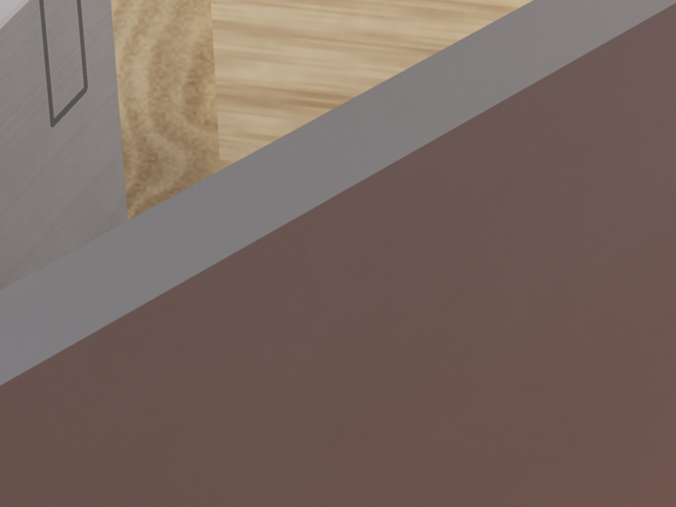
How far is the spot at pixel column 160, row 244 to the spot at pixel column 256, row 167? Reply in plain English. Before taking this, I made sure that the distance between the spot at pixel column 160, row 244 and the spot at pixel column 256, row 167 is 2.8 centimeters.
Taking depth into account, the spot at pixel column 160, row 244 and the spot at pixel column 256, row 167 are 2.8 centimeters apart.

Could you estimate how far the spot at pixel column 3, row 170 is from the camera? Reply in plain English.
The camera sees the spot at pixel column 3, row 170 at a depth of 67.1 centimeters.

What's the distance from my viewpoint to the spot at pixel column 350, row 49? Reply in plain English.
The spot at pixel column 350, row 49 sits 95.3 centimeters from the camera.

